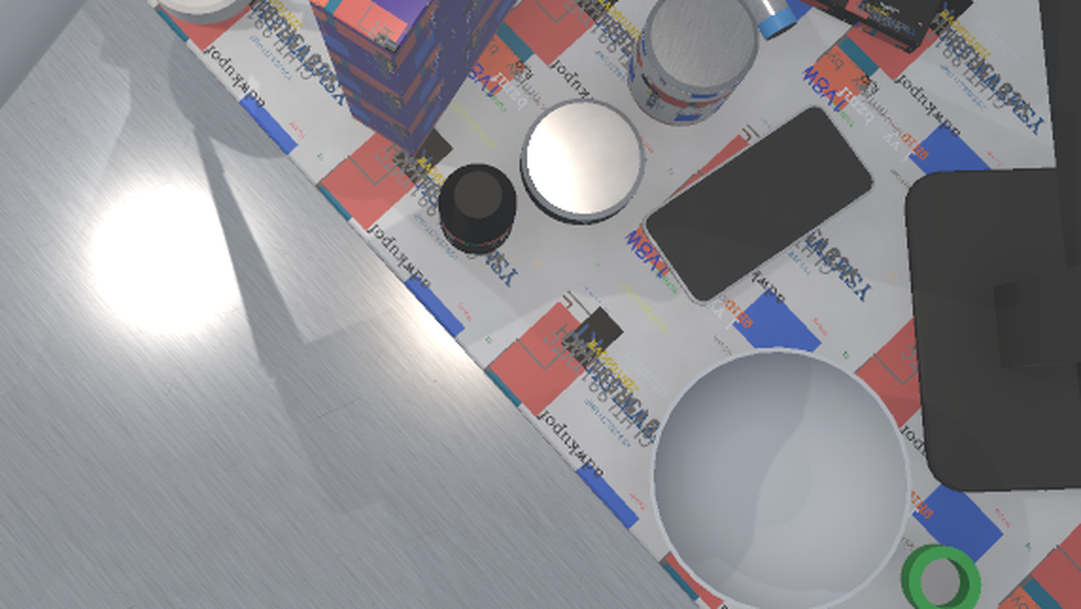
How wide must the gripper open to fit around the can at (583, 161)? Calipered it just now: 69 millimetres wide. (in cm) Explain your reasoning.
Real size = 6.9 cm (as stated)
There's nothing to calculate: the width is 6.9 cm.
